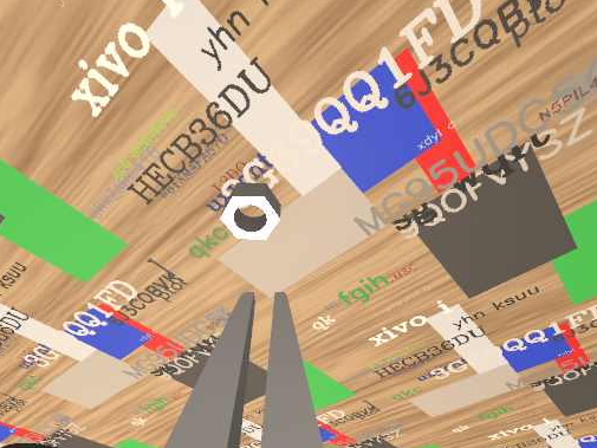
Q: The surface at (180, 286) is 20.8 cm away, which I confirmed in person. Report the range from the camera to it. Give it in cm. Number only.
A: 20.8
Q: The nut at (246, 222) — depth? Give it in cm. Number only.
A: 17.1
